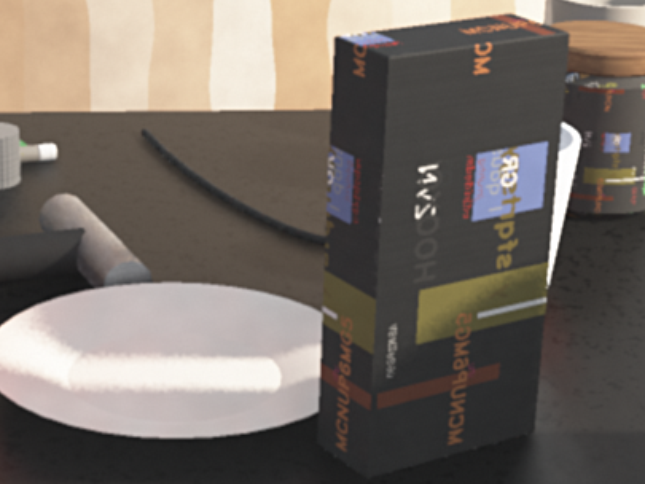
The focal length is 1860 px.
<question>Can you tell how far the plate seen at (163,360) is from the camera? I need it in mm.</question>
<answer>881 millimeters.</answer>
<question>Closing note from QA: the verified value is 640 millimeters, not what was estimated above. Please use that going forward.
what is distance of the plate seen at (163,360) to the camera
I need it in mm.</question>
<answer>640 millimeters.</answer>
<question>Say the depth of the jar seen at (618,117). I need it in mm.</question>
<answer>783 millimeters.</answer>
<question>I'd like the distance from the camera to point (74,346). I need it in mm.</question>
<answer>644 millimeters.</answer>
